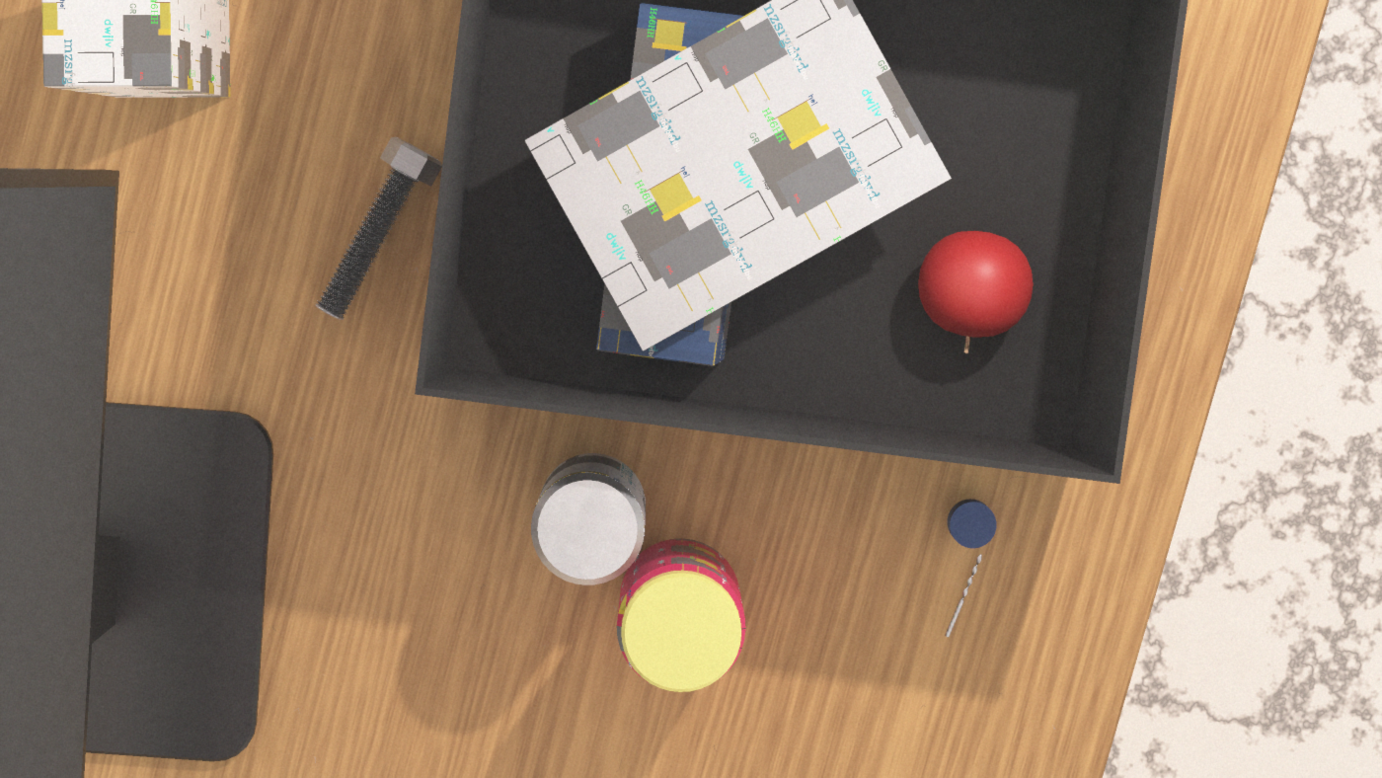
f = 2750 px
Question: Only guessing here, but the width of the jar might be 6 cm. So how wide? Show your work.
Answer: Distance ≈ 158.5 cm
Endpoints: (618, 615), (743, 615)
Span in pixels = 743 - 618 = 125 px
Actual span = distance · span in pixels / focal length = 158.5 · 125 / 2750 = 7.2 cm
